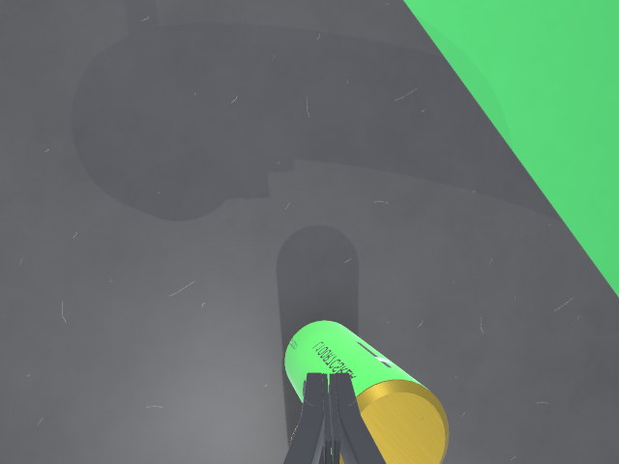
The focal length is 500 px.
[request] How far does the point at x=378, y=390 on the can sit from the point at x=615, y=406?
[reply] 295 millimeters
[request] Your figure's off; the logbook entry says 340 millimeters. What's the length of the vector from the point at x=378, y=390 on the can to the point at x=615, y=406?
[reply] 340 millimeters
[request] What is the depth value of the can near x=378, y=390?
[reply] 247 millimeters
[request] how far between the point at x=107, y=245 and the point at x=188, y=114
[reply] 111 millimeters
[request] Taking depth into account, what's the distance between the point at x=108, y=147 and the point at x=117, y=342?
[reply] 141 millimeters
